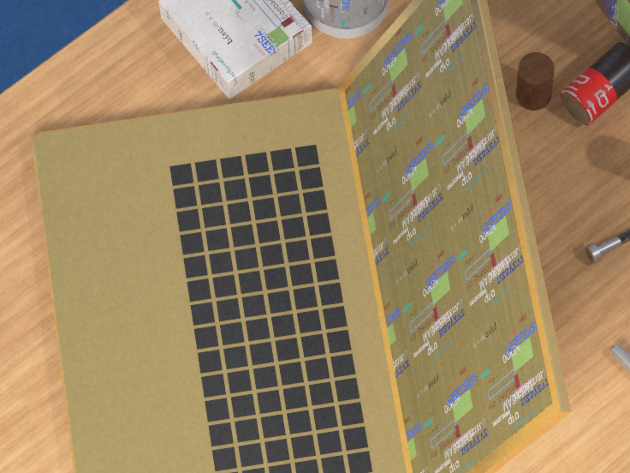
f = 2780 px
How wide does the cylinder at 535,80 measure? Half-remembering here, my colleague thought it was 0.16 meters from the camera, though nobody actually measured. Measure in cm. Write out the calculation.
Depth ≈ 208.5 cm
Edge pixels: (517, 79), (552, 82)
Size in the image = √((552 − 517)² + (82 − 79)²) = 35 px
True size = depth × size in the image ÷ focal length = 208.5 × 35 ÷ 2780 = 2.6 cm
